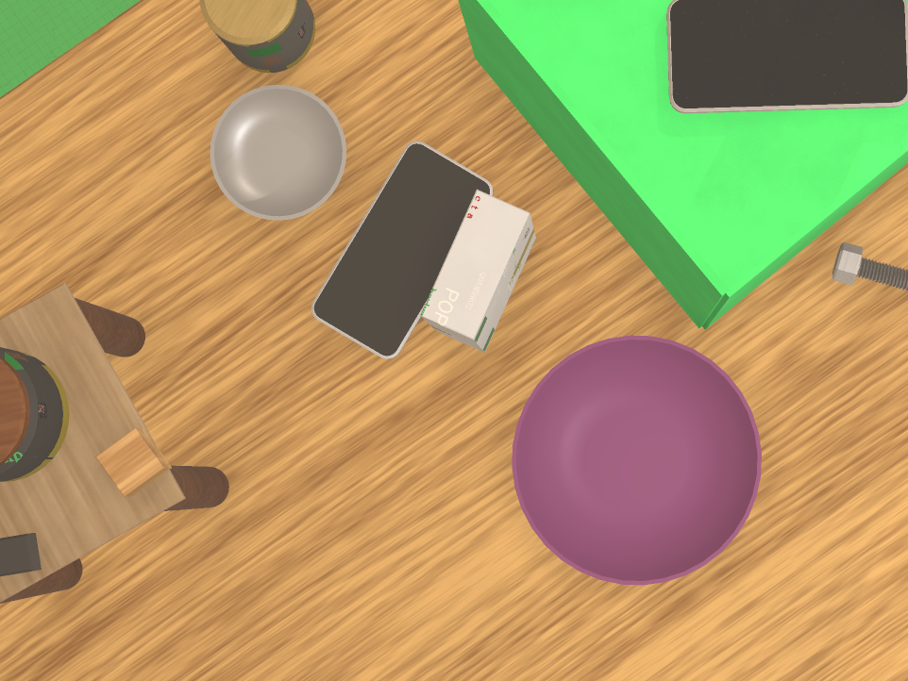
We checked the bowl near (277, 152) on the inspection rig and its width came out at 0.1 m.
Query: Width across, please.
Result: 0.1 m
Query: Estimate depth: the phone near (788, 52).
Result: approx. 1.47 m
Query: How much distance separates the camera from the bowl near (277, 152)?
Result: approx. 1.8 m
